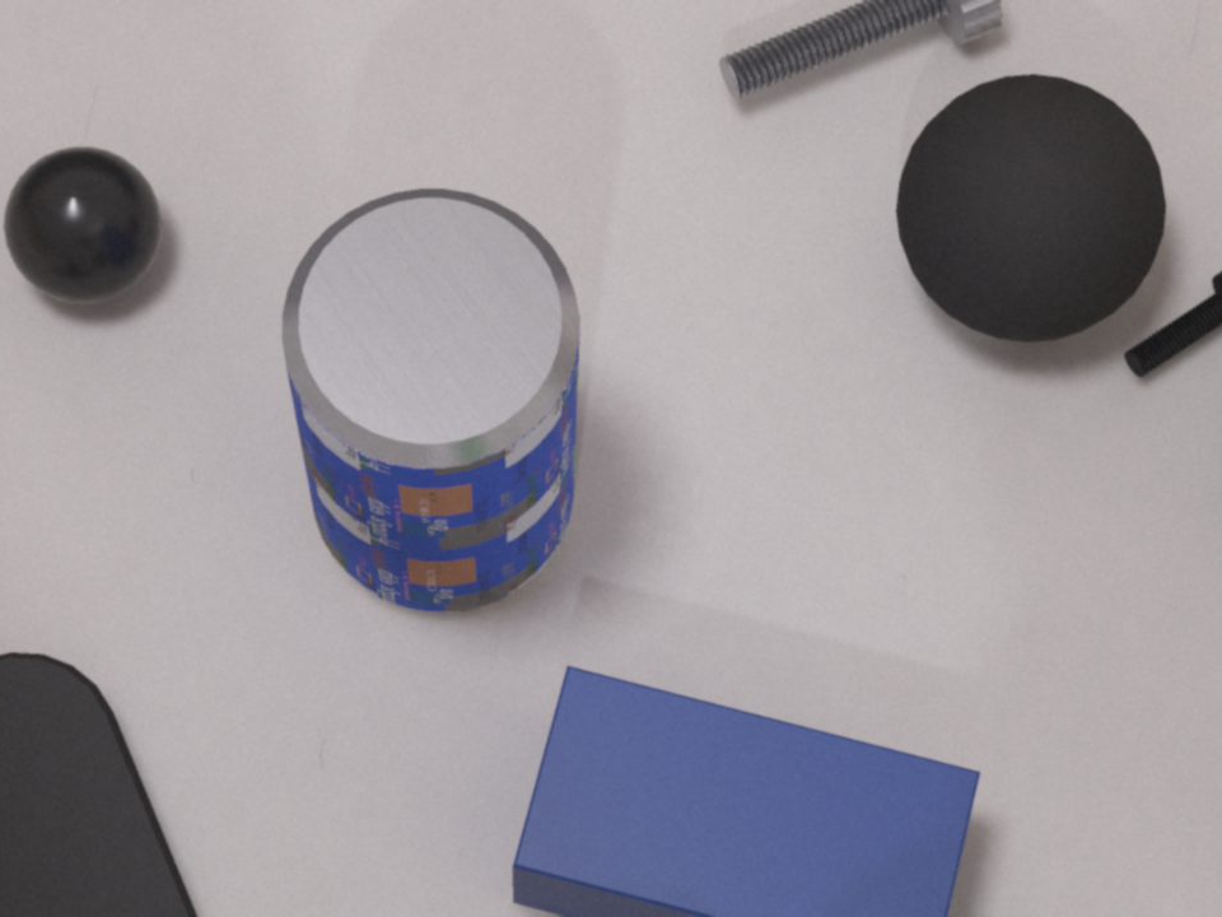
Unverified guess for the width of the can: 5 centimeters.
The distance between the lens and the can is 77.5 centimeters.
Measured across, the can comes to 6.4 centimeters.
